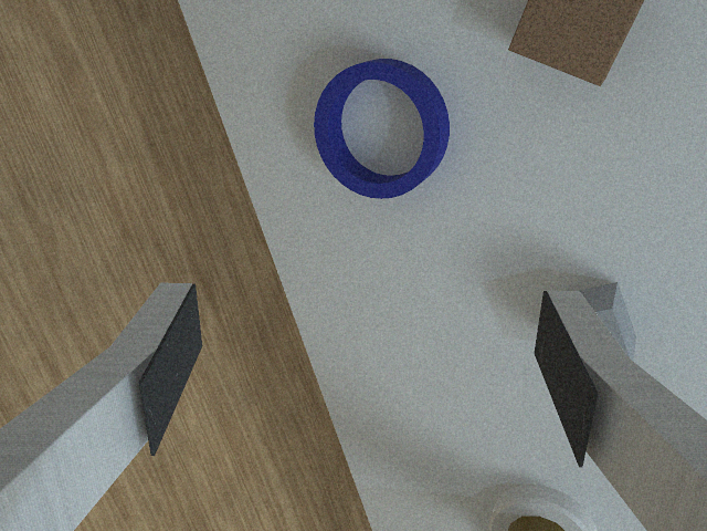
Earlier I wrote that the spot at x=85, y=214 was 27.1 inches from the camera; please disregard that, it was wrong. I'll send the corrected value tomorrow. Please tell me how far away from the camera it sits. It's about 28.3 inches away.
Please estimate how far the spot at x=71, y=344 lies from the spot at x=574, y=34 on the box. About 22.1 inches apart.
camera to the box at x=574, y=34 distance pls Roughly 15.2 inches.
